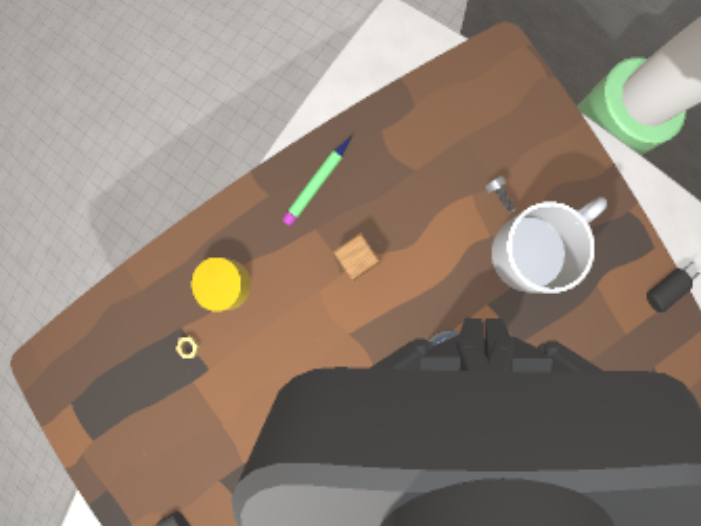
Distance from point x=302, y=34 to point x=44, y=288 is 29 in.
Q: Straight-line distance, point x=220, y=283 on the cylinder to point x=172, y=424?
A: approximately 5.1 in
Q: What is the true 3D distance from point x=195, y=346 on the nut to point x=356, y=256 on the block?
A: approximately 5.8 in
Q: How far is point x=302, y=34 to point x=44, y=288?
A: 29 in
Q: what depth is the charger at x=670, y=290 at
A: approximately 14.5 in
